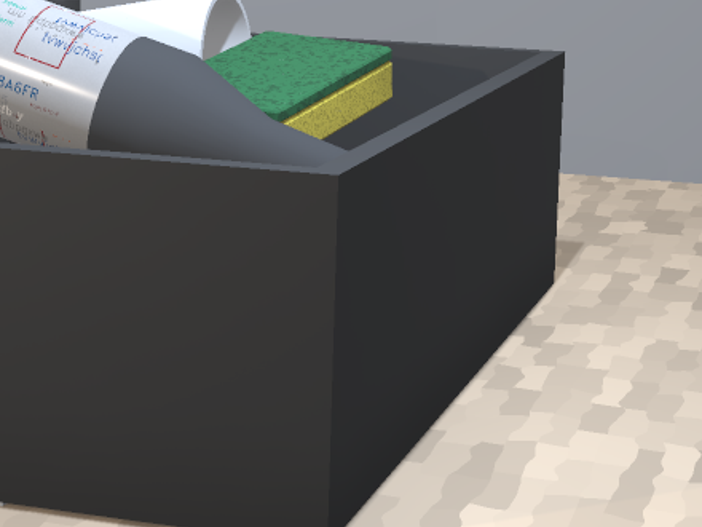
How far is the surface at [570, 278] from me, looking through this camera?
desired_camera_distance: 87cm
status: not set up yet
100.7cm
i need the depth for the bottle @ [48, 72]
76.6cm
